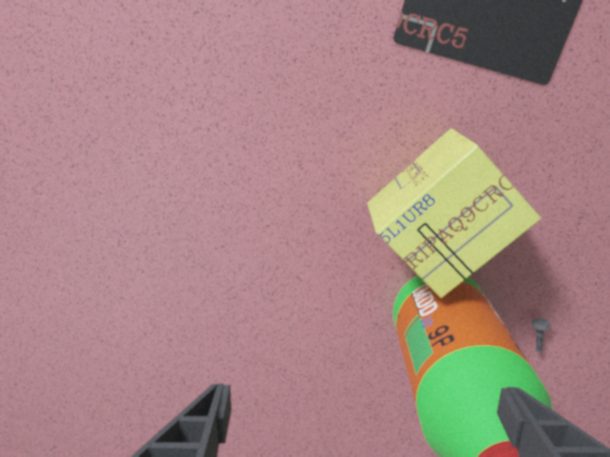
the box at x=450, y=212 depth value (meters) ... 0.249
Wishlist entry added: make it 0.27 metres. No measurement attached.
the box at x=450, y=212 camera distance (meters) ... 0.249
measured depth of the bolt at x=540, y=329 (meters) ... 0.316
